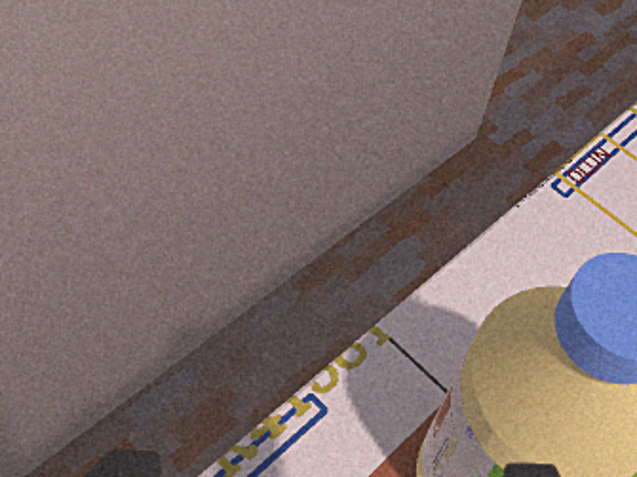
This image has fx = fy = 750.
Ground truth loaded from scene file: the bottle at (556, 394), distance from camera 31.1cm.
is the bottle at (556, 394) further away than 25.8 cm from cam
Yes
